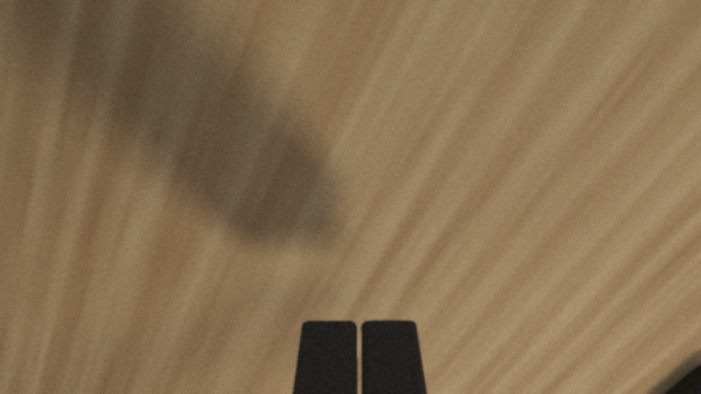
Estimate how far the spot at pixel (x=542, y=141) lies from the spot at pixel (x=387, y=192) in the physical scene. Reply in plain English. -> 0.04 metres or so.
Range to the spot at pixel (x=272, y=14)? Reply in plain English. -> Maybe 0.104 metres.
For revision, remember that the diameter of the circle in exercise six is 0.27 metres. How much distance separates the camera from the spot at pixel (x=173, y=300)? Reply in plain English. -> 0.145 metres or so.
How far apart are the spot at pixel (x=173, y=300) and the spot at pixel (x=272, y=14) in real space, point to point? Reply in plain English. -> I'd say 0.088 metres.
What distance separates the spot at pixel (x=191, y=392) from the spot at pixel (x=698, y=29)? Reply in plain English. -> Estimated: 0.176 metres.
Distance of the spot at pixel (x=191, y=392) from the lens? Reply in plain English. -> 0.166 metres or so.
